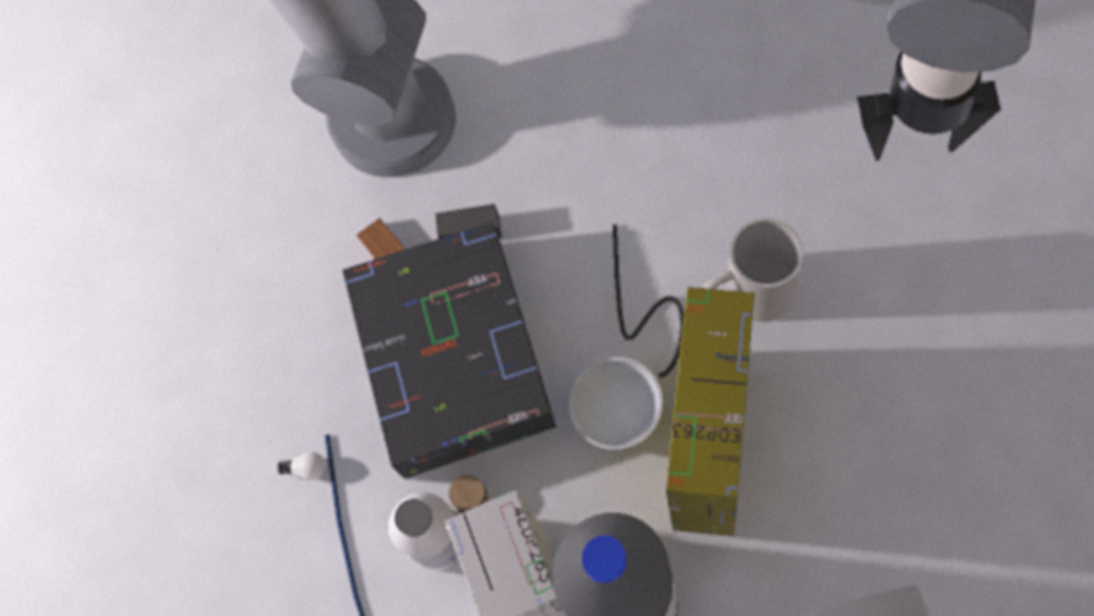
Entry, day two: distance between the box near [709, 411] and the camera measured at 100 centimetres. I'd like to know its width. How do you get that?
Depth = 100.0 cm (from the question)
Edge pixels: (676, 408), (743, 414)
Size in the image = √((743 - 676)² + (414 - 408)²) = 67 px
Focal length ≈ 1350 px
Actual size = depth × size in the image / focal length = 100.0 × 67 / 1350 = 5.0 cm
